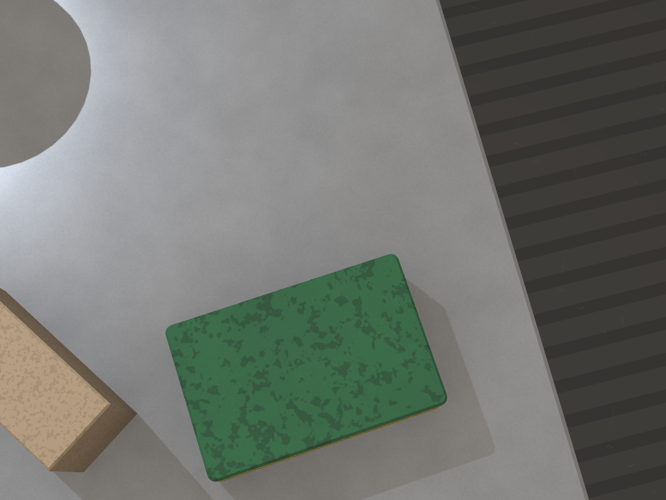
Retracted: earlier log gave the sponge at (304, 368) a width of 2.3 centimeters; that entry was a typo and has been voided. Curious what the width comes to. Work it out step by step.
Distance from the camera ≈ 38.8 cm
Opposite edges: (278, 290), (330, 444)
Span in the image = √((330 − 278)² + (444 − 290)²) = 163 px
Focal length ≈ 990 px
Actual span = distance from the camera × span in the image / focal length = 38.8 × 163 / 990 = 6.4 cm
